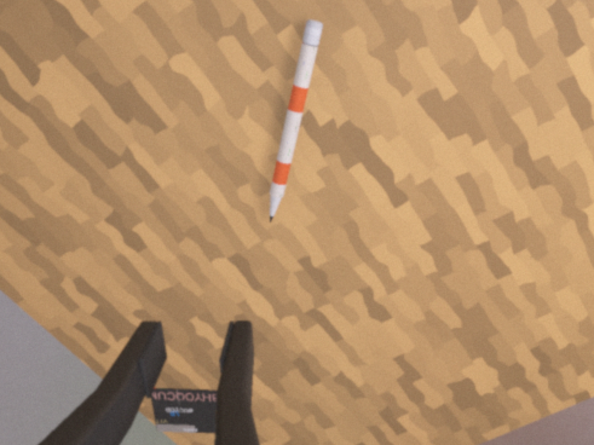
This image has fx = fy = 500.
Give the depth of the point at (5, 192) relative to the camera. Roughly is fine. approximately 37 cm
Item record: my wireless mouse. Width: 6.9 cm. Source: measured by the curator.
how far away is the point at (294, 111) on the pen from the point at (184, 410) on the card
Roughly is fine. approximately 30 cm
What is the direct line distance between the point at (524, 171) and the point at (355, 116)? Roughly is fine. approximately 12 cm
